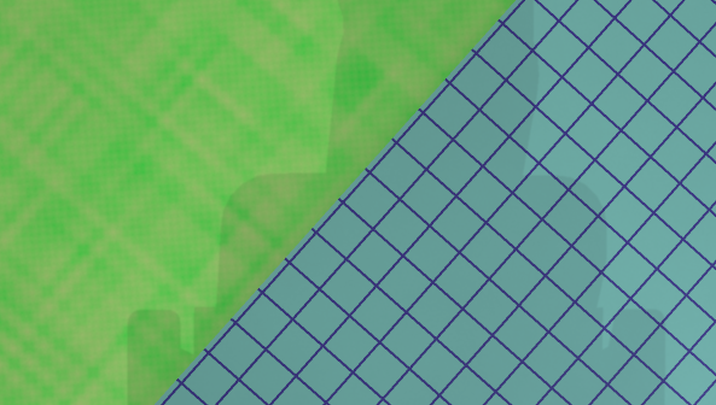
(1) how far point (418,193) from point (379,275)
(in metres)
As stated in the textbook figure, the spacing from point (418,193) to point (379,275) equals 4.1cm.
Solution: 0.041 metres
